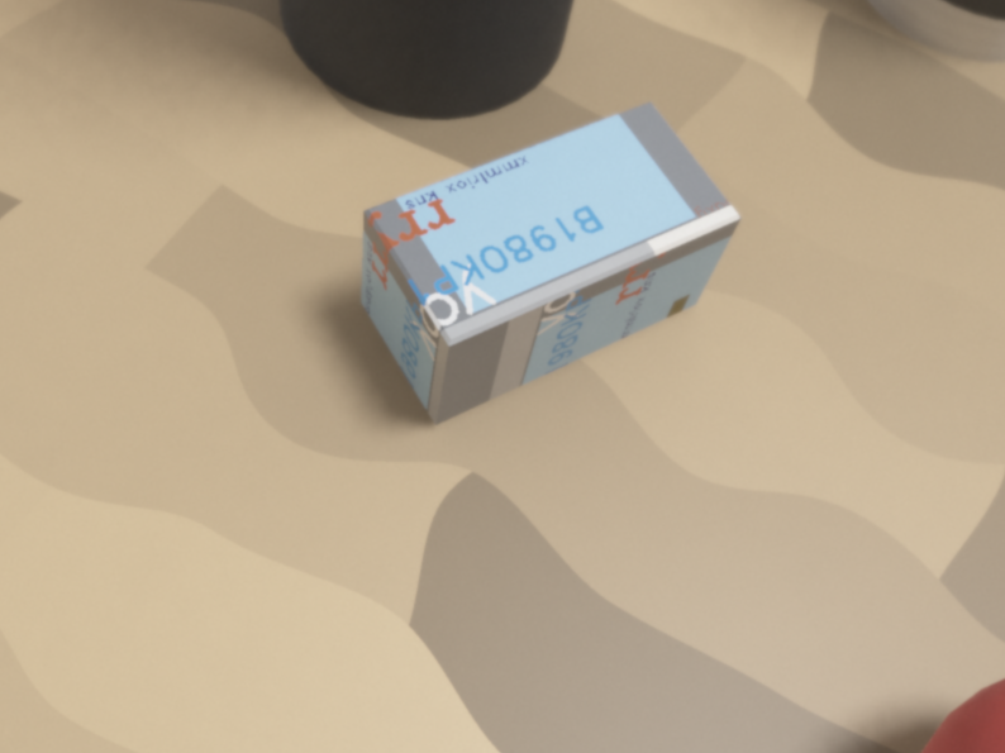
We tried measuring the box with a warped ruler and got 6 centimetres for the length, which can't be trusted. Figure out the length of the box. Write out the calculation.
Depth ~ 23.5 cm
Edges: (377, 328), (708, 174)
Size in the image = sqrt((708 - 377)**2 + (328 - 174)**2) = 365 px
Focal length ~ 1090 px
Physical size = depth * size in the image / focal length = 23.5 * 365 / 1090 = 7.9 cm
